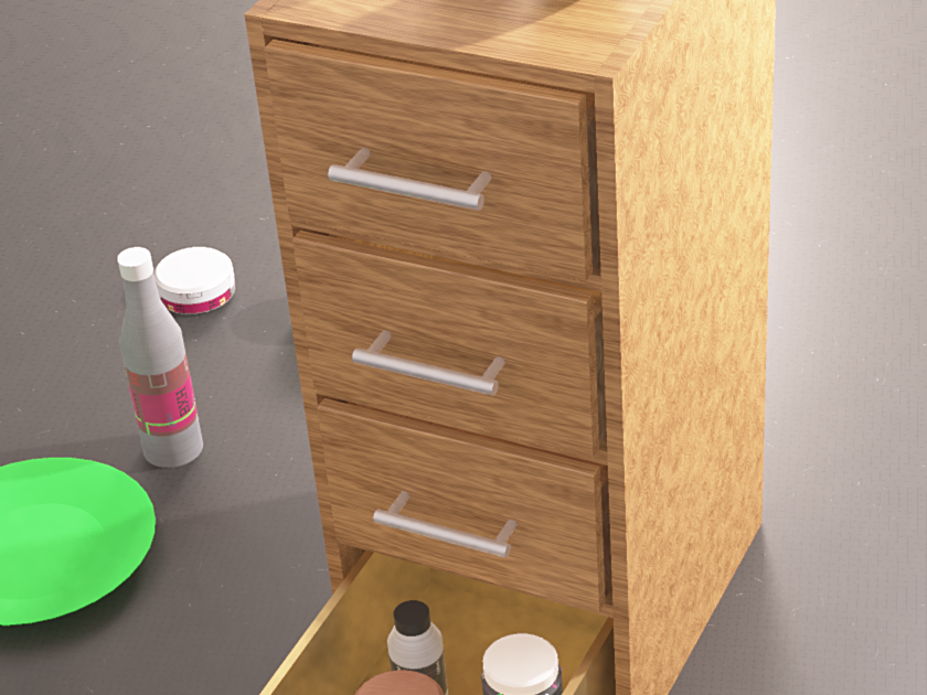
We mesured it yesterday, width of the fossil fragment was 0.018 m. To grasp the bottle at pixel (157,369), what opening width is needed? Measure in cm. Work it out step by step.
Depth ≈ 206.0 cm
Endpoints: (123, 363), (185, 351)
Size in pixels = √((185 - 123)² + (363 - 351)²) = 63 px
Focal length ≈ 2160 px
Real size = depth × size in pixels / focal length = 206.0 × 63 / 2160 = 6.0 cm
